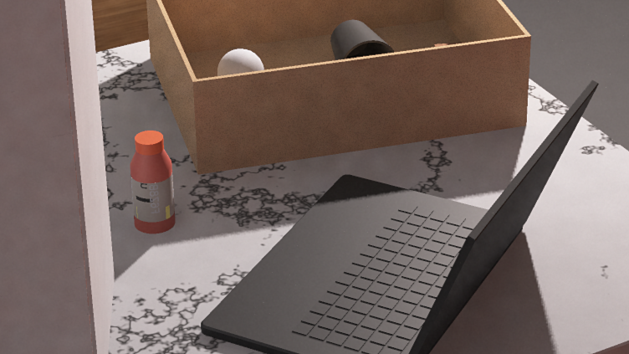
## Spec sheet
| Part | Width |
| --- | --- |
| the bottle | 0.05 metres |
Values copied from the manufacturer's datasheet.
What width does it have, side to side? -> 0.05 metres
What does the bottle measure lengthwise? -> 0.13 metres.
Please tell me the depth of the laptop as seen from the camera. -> It's 2.12 metres away.
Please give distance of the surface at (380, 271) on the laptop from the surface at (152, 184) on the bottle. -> It comes to 0.3 metres.
